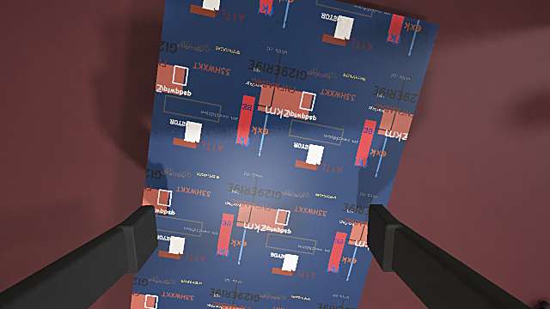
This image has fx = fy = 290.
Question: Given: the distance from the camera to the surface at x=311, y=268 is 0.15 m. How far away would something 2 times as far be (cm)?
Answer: 30

